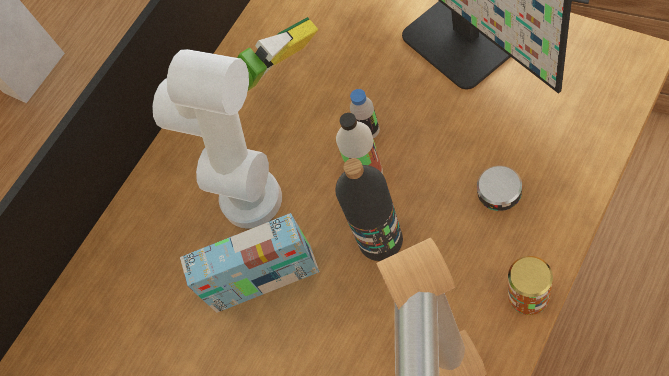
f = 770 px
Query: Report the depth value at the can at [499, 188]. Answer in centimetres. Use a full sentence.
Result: The camera sees the can at [499, 188] at a depth of 147 centimeters.
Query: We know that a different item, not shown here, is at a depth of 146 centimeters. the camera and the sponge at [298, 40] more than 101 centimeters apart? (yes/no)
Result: Yes.
